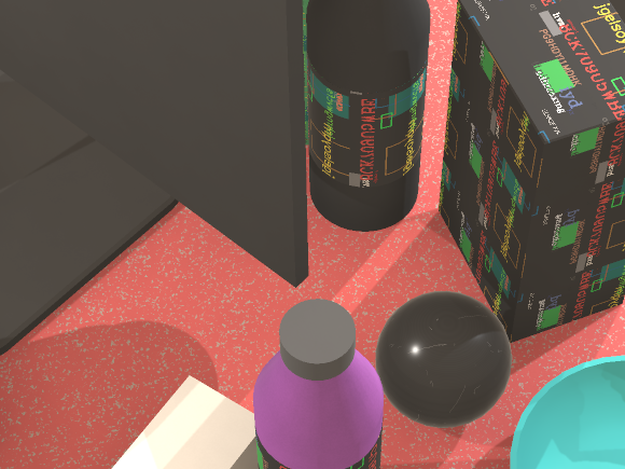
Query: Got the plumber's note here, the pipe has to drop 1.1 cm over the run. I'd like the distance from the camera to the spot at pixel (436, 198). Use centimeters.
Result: Approx. 87.5 cm
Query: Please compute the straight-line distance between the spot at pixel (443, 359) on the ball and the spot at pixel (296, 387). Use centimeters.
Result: Approx. 12.6 cm
